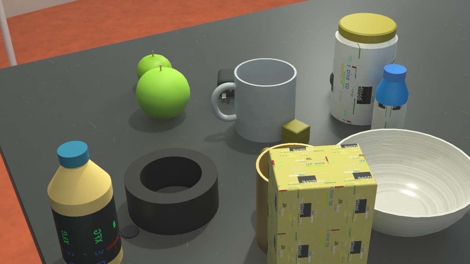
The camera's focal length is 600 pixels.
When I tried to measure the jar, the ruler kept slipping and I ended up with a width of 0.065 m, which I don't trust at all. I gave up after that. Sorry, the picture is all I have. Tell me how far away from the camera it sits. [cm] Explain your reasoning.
Real size ≈ 7.3 cm
Endpoints: (333, 65), (382, 72)
Apparent size = √((382 - 333)² + (72 - 65)²) = 49 px
Depth = focal length · real size / apparent size = 600 · 7.3 / 49 = 89.4 cm
